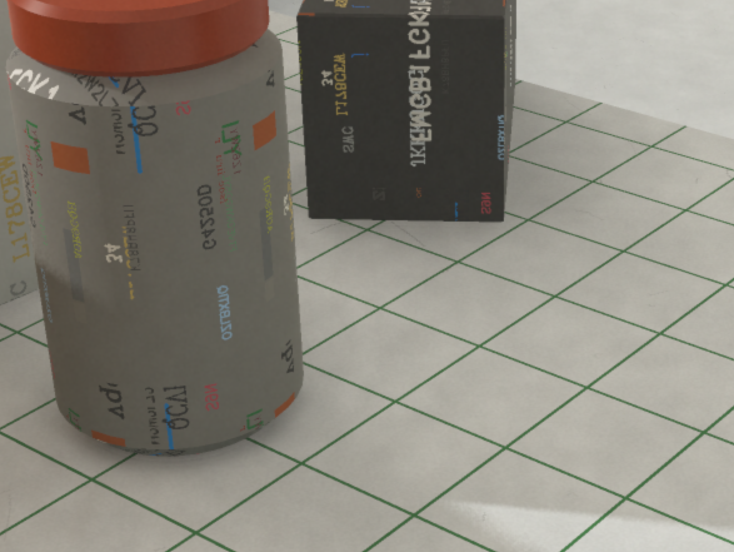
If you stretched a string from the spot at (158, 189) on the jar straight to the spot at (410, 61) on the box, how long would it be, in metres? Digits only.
0.147
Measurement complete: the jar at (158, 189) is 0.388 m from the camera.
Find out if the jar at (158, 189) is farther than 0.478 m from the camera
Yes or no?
No
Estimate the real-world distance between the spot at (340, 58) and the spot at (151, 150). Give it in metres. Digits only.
0.144
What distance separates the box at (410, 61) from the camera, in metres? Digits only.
0.515
